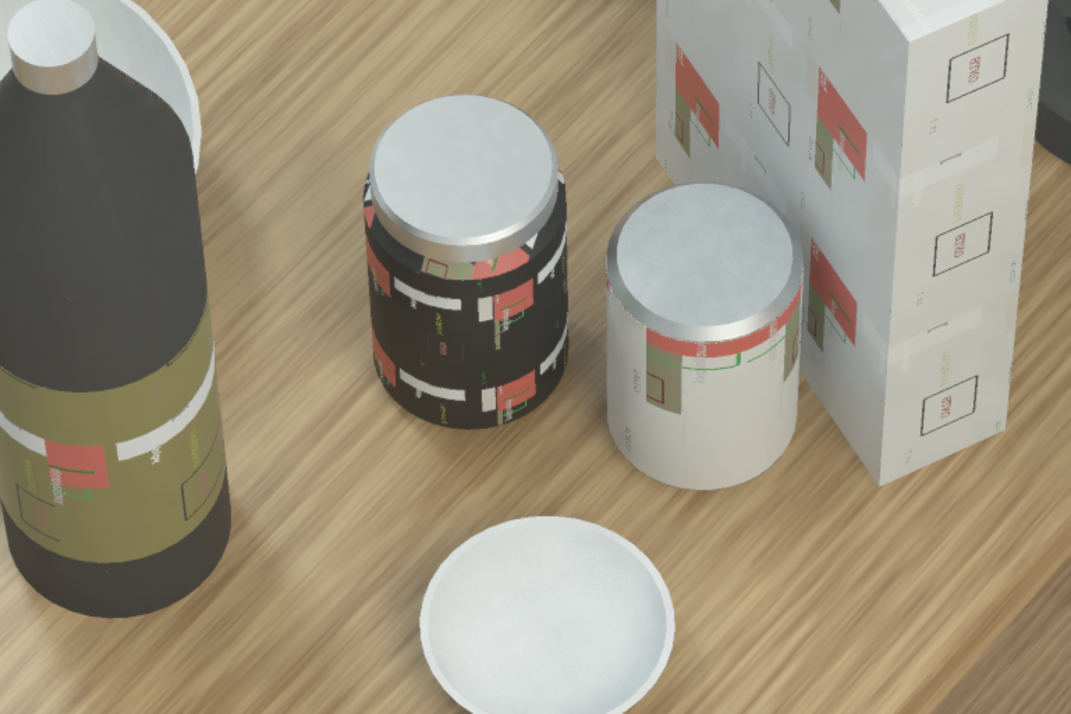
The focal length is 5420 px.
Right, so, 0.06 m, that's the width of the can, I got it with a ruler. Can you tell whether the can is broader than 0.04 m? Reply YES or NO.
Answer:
YES.
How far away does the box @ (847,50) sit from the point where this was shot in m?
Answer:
It's 1.59 m away.
